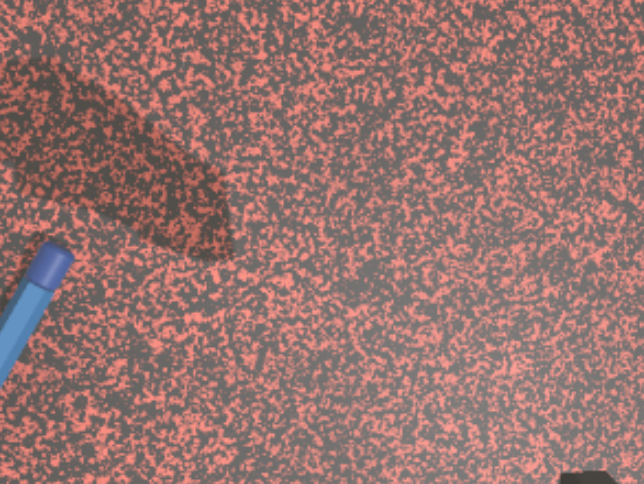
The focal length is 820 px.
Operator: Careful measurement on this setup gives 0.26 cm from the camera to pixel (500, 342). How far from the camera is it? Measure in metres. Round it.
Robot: That 0.26 cm doesn't fit this picture. I'd estimate 0.26 m.
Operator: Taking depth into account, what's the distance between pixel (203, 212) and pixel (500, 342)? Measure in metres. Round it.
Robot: about 0.1 m
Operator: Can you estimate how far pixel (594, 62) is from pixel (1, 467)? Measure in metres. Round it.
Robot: about 0.22 m
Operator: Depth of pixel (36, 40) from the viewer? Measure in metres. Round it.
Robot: about 0.23 m
